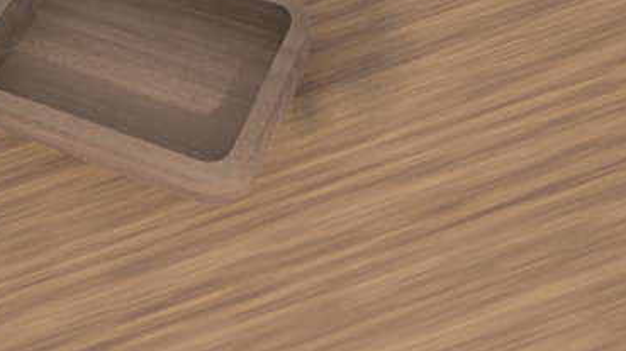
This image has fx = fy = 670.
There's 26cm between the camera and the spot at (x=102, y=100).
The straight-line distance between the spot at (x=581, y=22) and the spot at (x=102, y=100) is 19.5cm.
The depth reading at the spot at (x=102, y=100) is 26cm.
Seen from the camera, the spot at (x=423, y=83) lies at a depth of 27cm.
